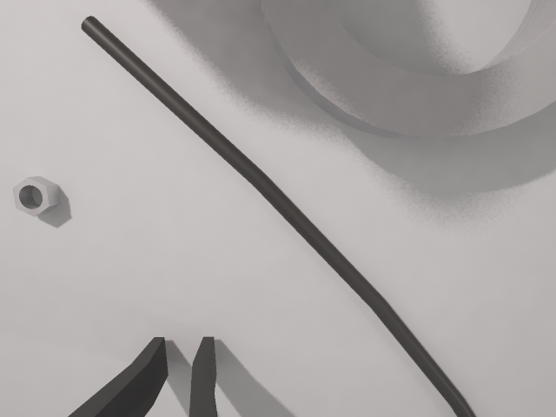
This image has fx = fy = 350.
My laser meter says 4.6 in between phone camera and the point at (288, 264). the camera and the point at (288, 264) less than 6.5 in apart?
yes
